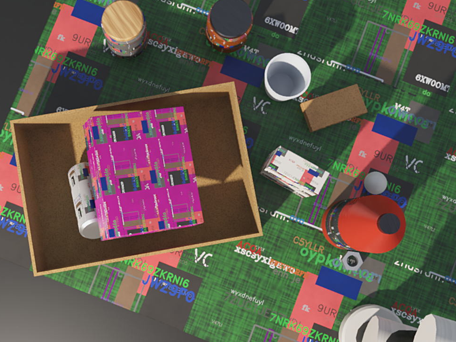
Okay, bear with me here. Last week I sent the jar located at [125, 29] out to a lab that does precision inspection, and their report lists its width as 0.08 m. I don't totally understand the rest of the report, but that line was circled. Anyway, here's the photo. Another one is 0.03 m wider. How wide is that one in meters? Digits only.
0.11
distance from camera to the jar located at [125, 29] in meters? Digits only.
1.61
